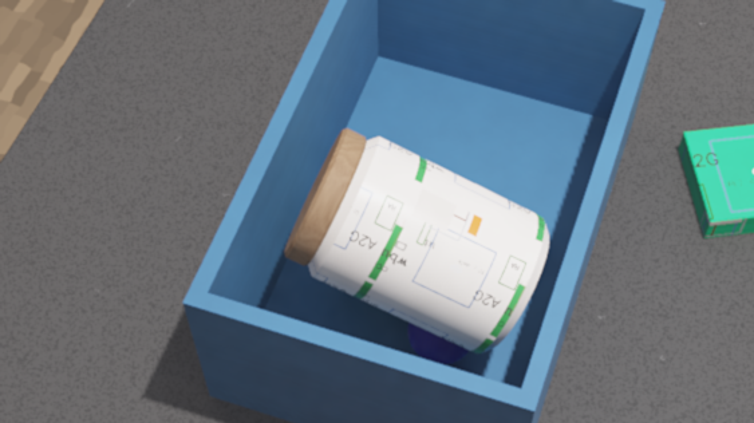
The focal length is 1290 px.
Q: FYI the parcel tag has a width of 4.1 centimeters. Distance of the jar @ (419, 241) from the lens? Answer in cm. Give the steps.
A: Real size ~ 8.5 cm
Edges: (386, 311), (454, 174)
Apparent size = sqrt((454 - 386)**2 + (311 - 174)**2) = 153 px
Distance = focal length * real size / apparent size = 1290 * 8.5 / 153 = 71.7 cm
